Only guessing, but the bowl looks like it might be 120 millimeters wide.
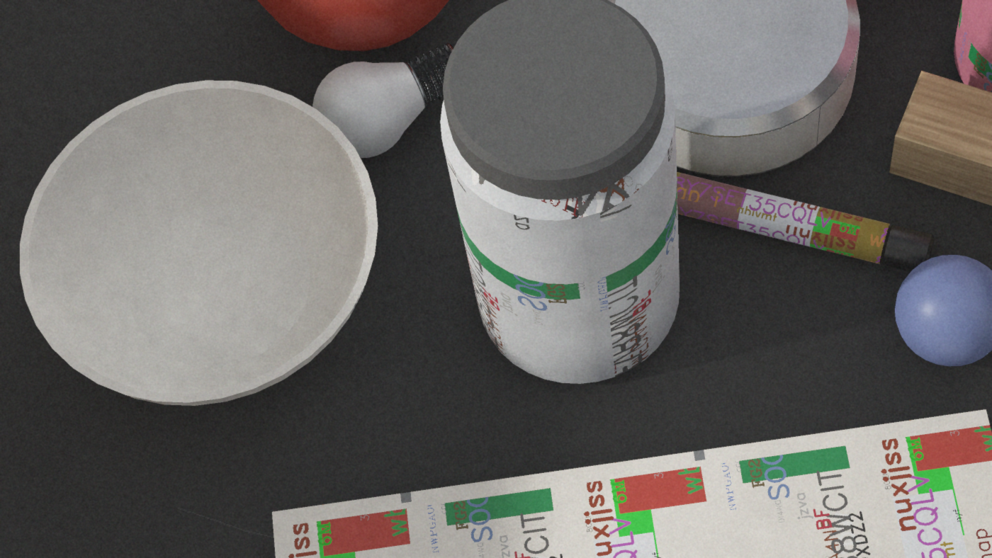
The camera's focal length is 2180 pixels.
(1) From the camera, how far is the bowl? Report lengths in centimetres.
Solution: ~73.1 cm.
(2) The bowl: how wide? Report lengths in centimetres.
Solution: ~11.5 cm.
